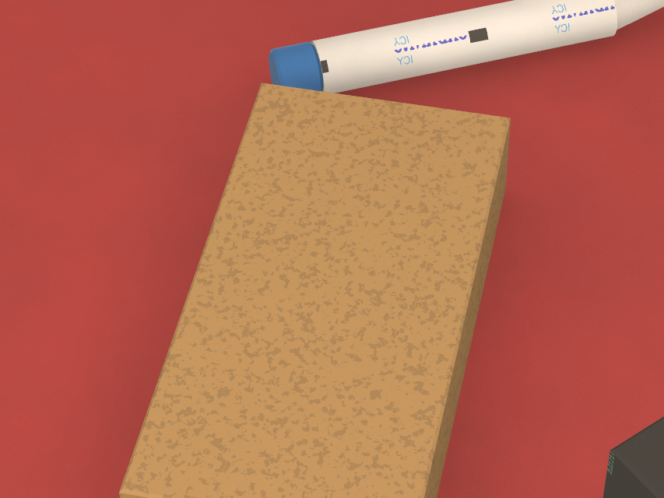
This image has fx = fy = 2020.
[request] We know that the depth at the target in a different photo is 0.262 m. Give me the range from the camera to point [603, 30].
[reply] I'd estimate 0.631 m.
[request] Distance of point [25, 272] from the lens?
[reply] The camera is 0.58 m from point [25, 272].
